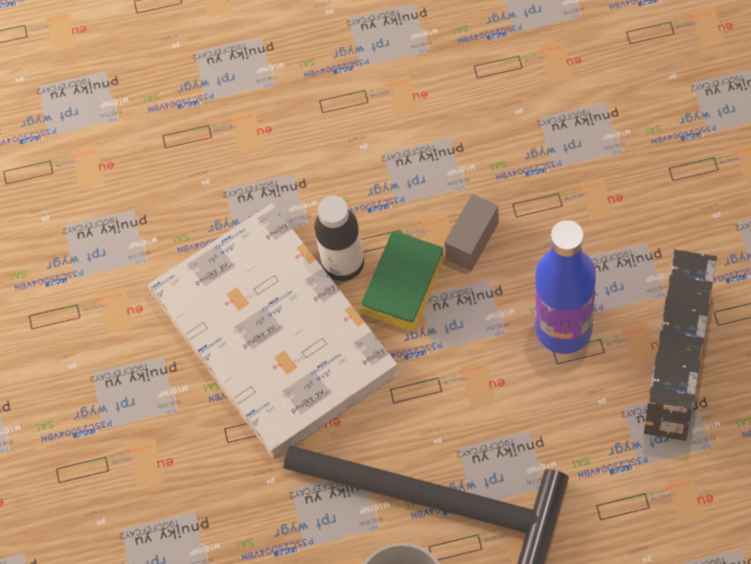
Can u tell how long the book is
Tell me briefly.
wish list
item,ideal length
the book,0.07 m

close to 0.23 m

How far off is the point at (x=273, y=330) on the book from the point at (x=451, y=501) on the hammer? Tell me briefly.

Roughly 0.26 m in a straight line.

